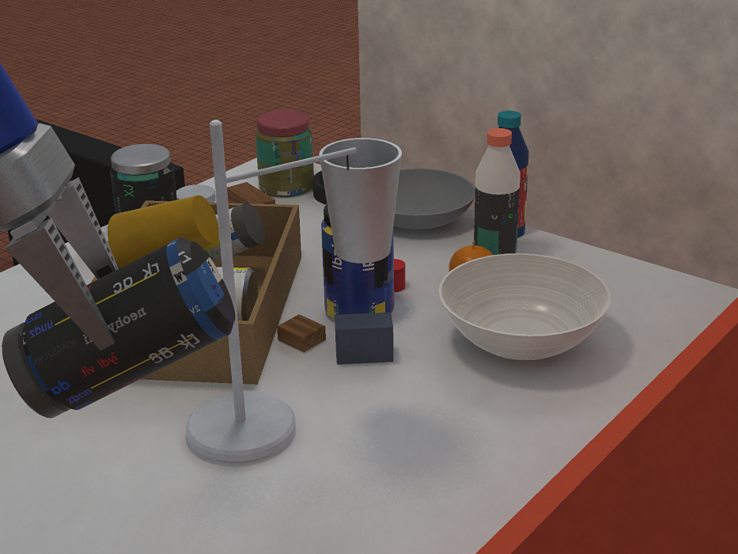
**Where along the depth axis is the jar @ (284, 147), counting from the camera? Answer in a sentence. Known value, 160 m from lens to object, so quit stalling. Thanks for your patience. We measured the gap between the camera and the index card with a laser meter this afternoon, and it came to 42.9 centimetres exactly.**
It looks closer to 163.5 centimetres, so I'd double-check that 160 m.

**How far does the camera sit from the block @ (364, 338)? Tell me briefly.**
Roughly 126.4 centimetres from the viewpoint.

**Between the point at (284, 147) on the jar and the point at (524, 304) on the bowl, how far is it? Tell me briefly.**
Estimated: 46 centimetres.

